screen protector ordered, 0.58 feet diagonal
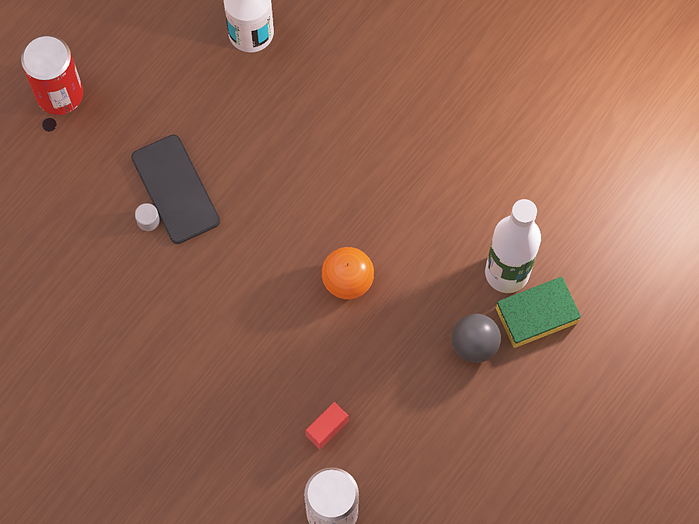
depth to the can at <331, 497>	7 feet.
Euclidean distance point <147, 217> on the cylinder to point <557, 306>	2 feet.
